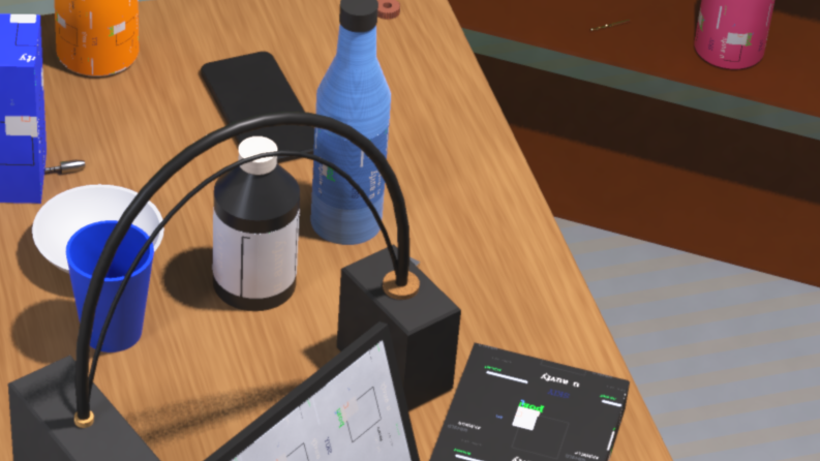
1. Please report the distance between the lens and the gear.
7.7 feet
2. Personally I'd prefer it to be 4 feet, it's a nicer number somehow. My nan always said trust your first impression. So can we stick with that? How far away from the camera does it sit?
7.7 feet
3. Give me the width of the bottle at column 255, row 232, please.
0.2 feet
